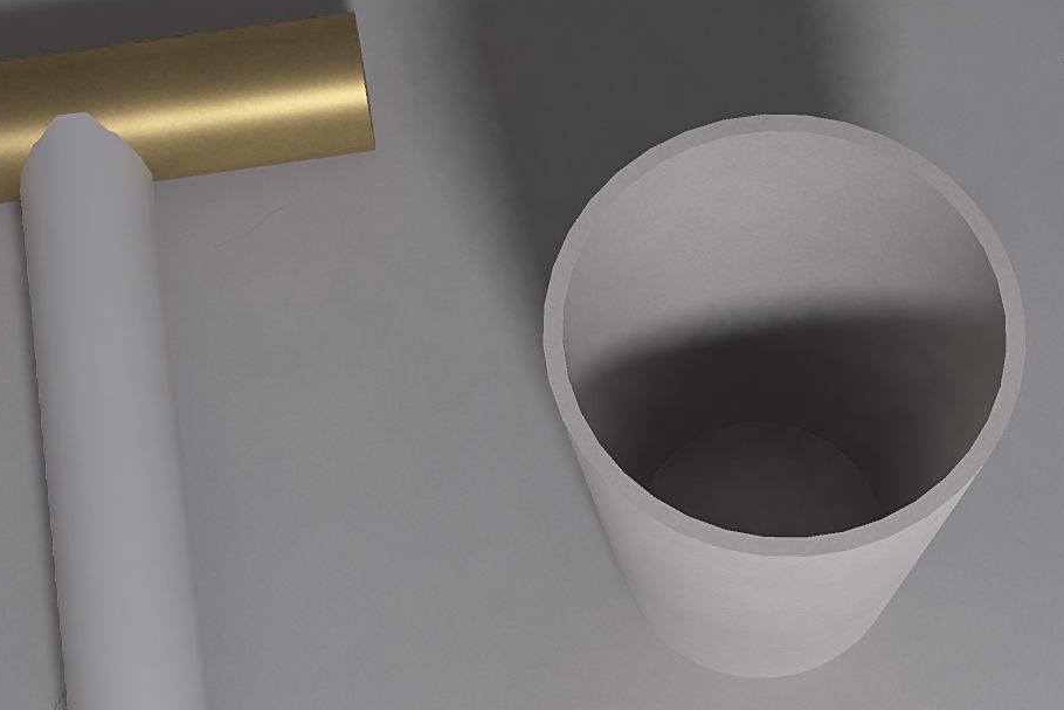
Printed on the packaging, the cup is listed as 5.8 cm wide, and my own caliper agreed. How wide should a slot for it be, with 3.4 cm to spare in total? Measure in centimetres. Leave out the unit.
9.2
